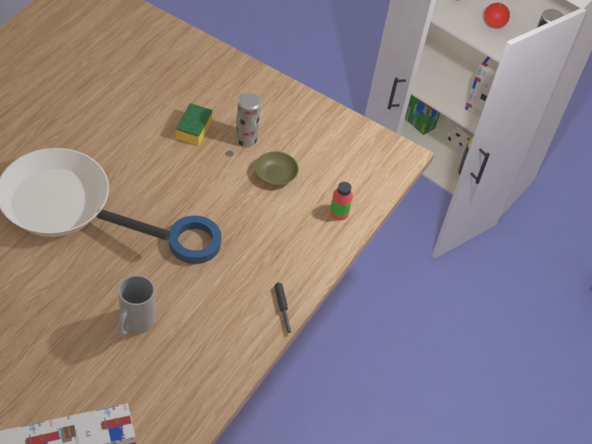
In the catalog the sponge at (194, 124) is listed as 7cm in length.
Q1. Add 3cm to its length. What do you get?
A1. 10cm

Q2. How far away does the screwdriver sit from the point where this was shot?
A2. approximately 158cm

